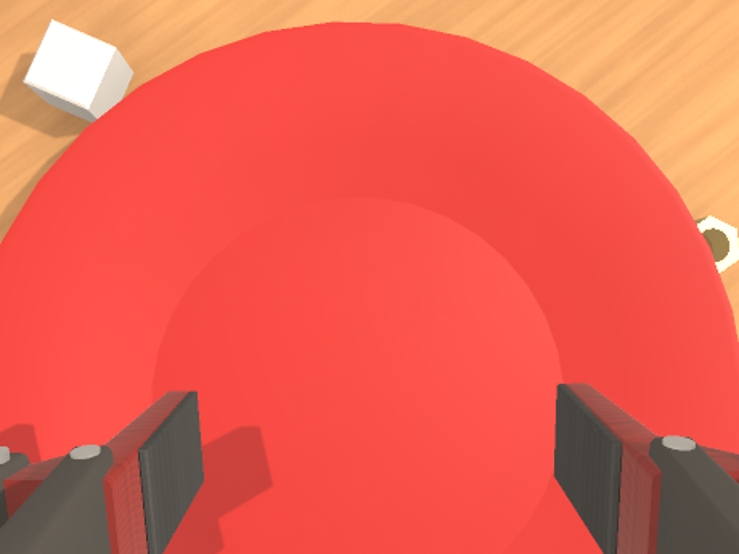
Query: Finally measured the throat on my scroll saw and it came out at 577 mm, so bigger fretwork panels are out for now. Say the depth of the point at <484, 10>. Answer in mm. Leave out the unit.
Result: 251
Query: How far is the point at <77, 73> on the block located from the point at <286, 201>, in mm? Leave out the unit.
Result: 80
